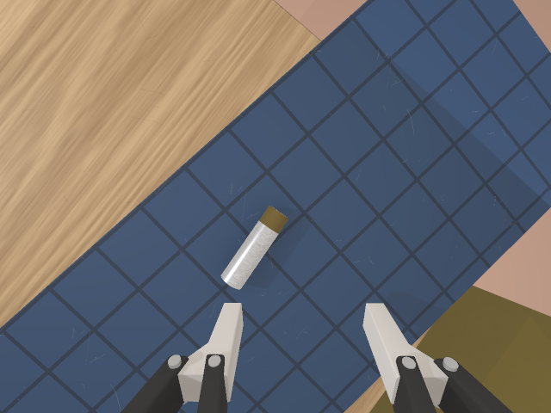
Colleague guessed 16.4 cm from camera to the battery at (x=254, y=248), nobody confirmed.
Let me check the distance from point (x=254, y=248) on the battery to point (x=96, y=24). 20.2 cm.
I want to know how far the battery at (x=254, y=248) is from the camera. 19.1 cm.
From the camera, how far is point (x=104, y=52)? 19.5 cm.
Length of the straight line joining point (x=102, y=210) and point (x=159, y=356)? 12.2 cm.
